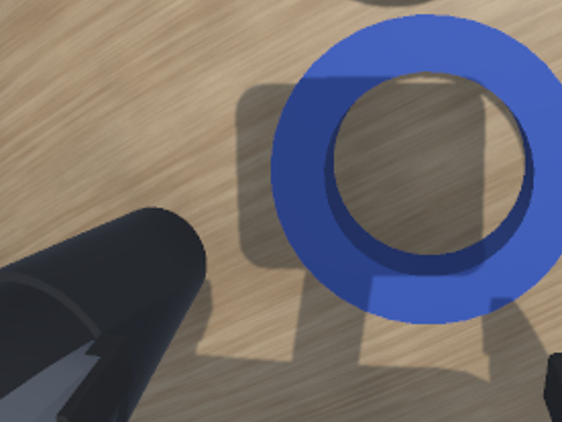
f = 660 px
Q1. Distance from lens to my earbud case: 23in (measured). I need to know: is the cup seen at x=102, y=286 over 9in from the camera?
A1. no

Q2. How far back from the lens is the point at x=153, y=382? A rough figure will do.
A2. 12in

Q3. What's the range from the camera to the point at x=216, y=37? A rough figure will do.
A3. 10in

